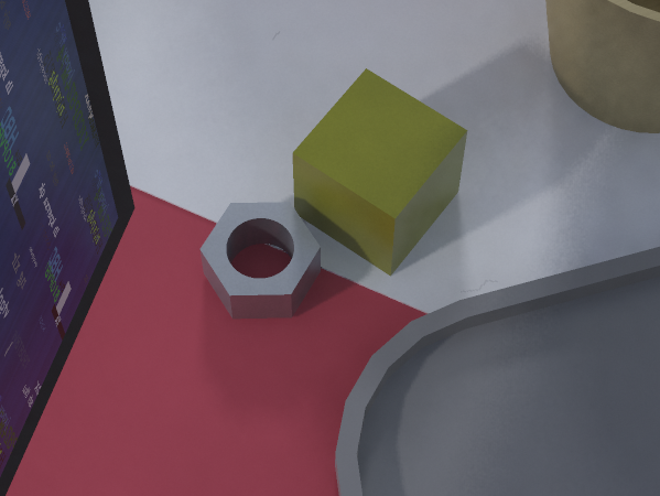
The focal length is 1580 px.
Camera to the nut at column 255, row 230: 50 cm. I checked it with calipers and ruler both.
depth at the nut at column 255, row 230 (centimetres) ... 50
